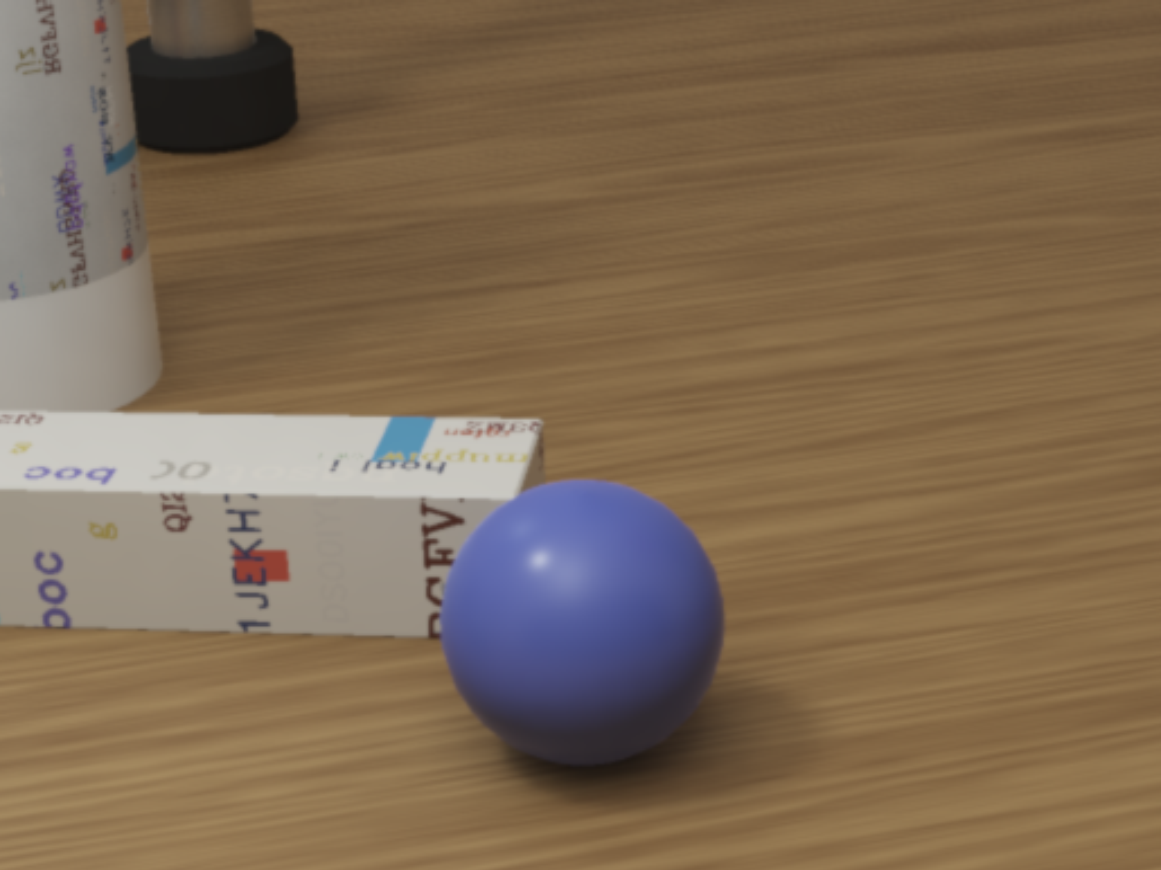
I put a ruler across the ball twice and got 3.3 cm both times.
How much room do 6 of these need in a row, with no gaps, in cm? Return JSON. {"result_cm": 19.8}
